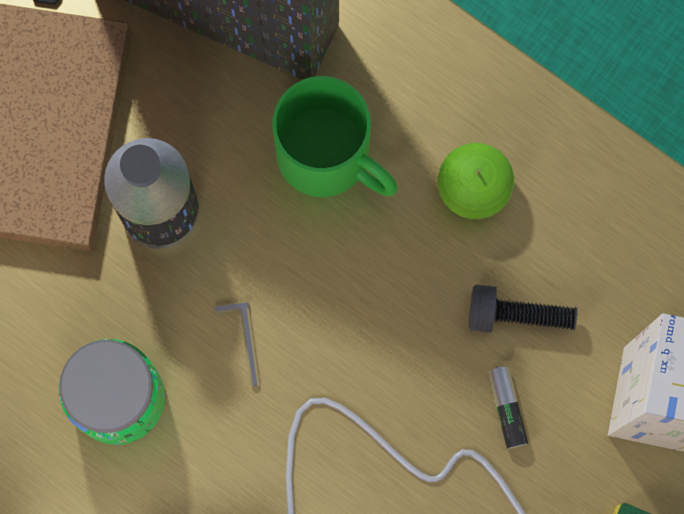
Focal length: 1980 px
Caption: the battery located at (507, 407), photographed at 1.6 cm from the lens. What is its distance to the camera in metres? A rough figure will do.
Roughly 1.6 m. The 1.6 cm figure must have the wrong number or unit.
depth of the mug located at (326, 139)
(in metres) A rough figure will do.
1.7 m.
